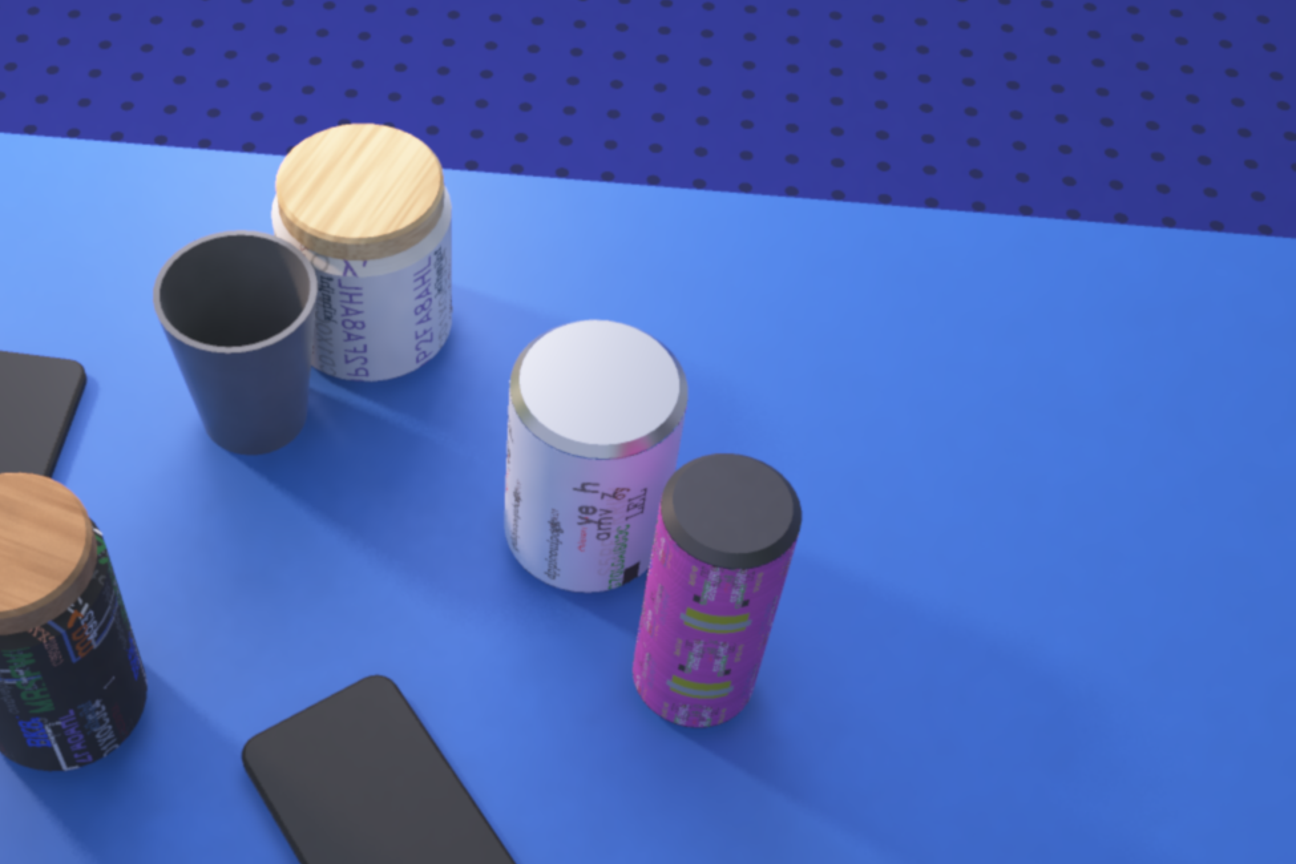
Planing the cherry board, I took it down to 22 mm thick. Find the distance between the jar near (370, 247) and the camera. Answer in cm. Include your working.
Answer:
True span ≈ 12.2 cm
Edge pixels: (338, 126), (403, 373)
Span in the image = sqrt((403 - 338)^2 + (373 - 126)^2) = 255 px
Focal length ≈ 1690 px
Distance = focal length * true span / span in the image = 1690 * 12.2 / 255 = 80.9 cm
